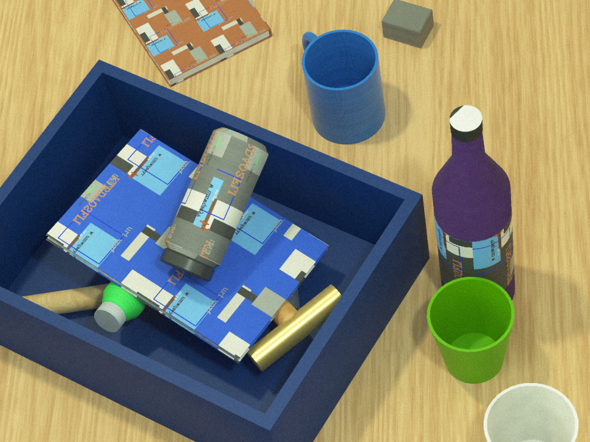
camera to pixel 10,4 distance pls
2.34 m
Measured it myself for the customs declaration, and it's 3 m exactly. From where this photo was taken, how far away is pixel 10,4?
3 m
